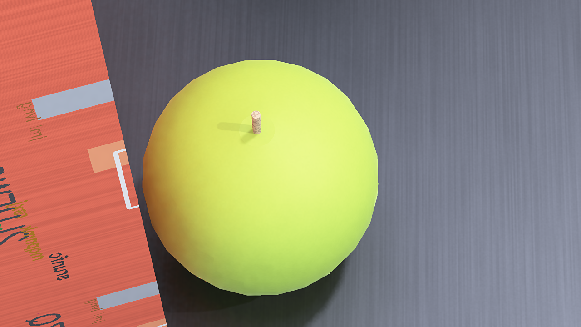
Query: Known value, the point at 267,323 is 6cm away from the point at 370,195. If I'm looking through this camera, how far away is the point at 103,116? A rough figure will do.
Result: 42cm
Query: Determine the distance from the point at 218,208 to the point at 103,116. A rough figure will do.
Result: 12cm
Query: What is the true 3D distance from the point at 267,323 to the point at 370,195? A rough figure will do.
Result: 6cm
